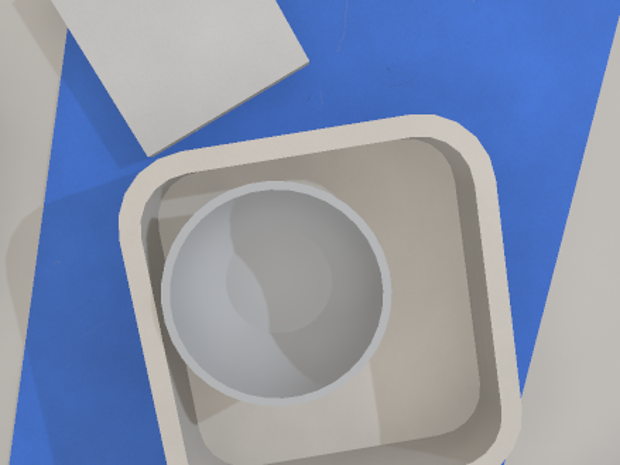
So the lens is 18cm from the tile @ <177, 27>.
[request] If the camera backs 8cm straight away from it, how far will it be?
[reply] 26cm.
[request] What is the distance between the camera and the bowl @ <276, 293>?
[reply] 19cm.
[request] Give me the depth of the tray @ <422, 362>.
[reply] 19.6cm.
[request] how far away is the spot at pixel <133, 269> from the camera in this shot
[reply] 17cm.
